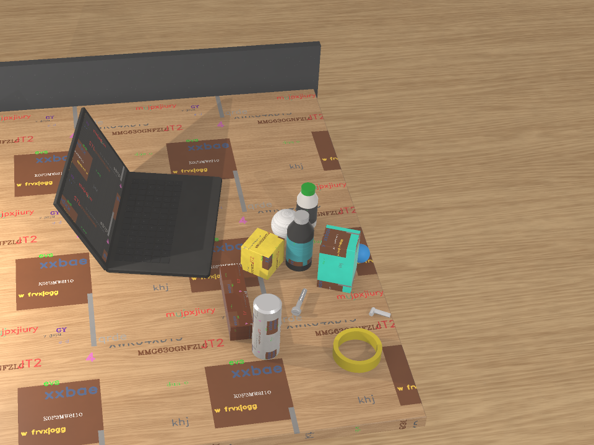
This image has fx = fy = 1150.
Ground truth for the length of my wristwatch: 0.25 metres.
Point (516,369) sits 3.09 metres from the camera.
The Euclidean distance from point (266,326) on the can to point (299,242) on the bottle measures 0.26 metres.
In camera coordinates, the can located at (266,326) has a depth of 2.12 metres.
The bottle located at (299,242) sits 2.32 metres from the camera.
